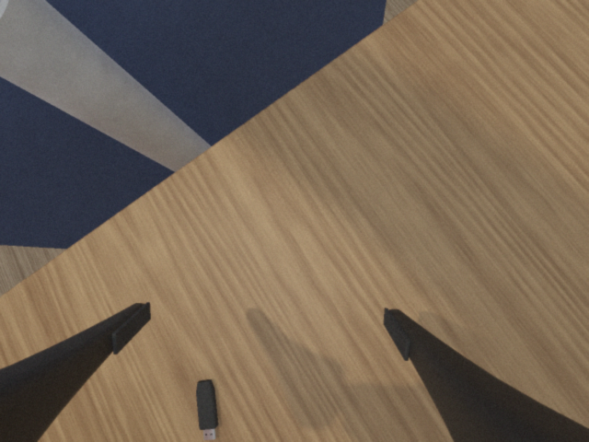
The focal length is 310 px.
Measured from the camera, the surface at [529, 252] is 18.8 centimeters away.
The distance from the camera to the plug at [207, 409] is 20.1 centimeters.
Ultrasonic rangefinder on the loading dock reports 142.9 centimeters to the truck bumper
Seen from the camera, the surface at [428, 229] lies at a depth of 20 centimeters.
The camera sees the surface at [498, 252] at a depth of 19.1 centimeters.
